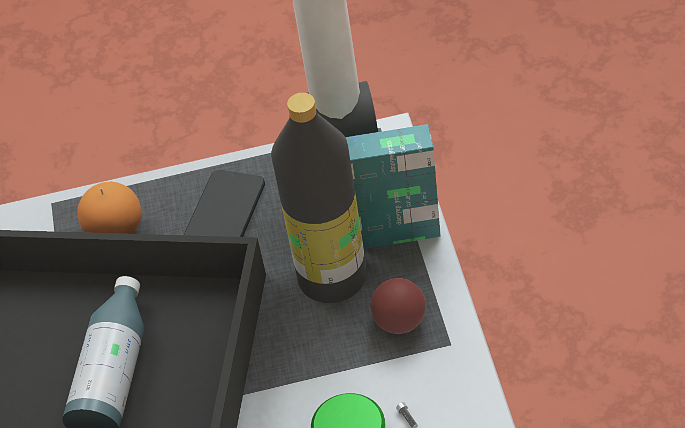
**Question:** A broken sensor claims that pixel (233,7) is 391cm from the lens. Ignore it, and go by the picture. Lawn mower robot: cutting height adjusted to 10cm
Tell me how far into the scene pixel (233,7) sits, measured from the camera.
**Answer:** That's 320cm.

